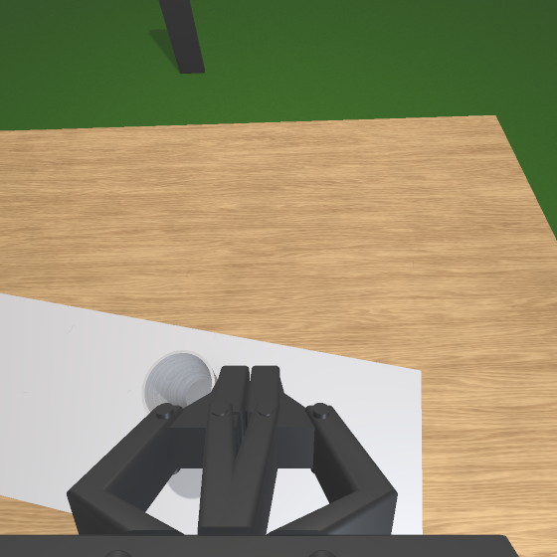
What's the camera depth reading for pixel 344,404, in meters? 0.4
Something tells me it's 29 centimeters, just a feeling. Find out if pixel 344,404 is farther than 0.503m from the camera nope
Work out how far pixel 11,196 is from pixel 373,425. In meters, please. 0.708
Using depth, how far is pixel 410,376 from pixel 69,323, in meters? 0.488
